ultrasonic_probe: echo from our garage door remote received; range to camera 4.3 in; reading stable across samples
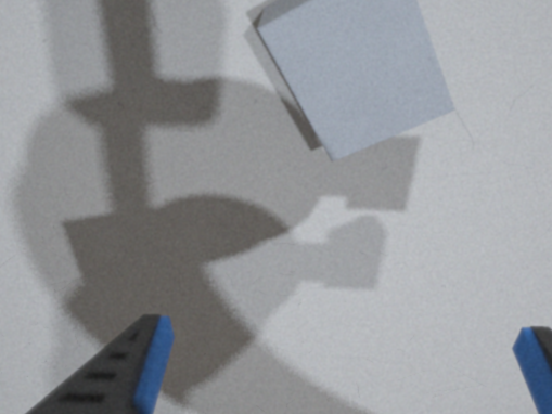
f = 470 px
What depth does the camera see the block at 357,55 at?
about 4.9 in
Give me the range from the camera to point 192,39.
about 5.8 in
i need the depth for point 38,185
about 7.4 in
